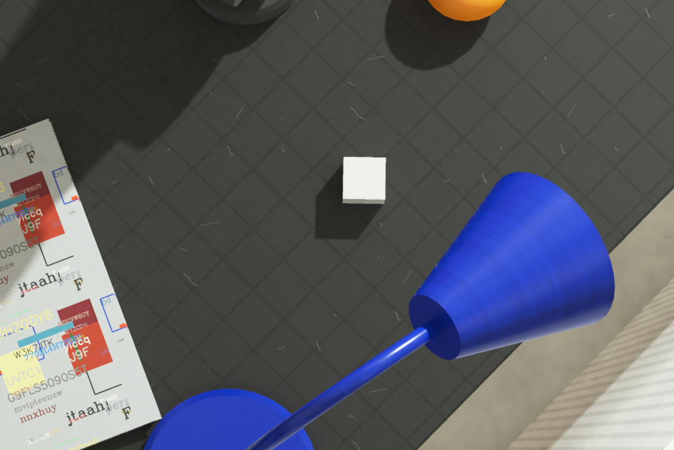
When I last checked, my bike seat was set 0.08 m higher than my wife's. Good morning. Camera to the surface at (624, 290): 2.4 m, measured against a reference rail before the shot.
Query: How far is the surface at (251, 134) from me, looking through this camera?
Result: 1.65 m from the camera.
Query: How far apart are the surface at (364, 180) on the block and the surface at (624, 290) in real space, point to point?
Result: 0.84 m
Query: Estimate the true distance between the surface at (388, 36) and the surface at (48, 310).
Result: Straight line: 0.32 m.
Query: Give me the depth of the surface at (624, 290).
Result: 2.4 m, going by the figure you gave.
